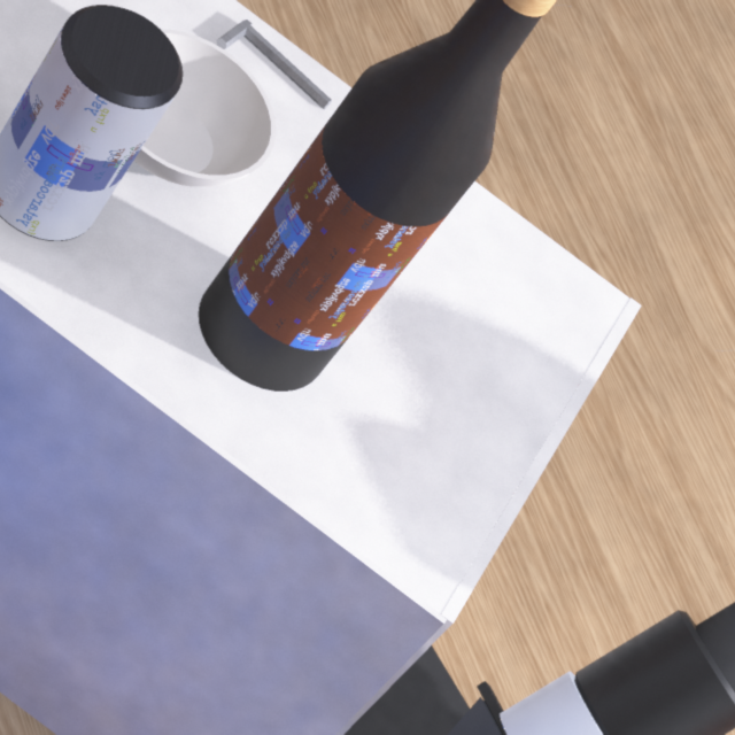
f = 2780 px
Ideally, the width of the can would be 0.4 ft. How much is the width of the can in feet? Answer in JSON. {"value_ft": 0.2}
